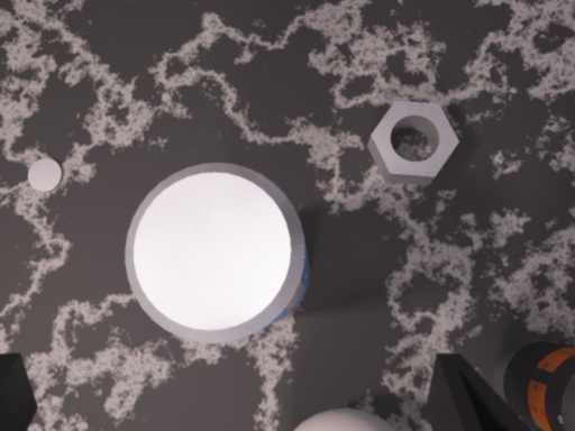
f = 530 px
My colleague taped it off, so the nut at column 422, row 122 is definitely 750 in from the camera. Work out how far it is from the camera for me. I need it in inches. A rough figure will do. 750 in can't be right. It looks like about 11 in.
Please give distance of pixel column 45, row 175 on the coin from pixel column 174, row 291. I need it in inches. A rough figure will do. 7 in
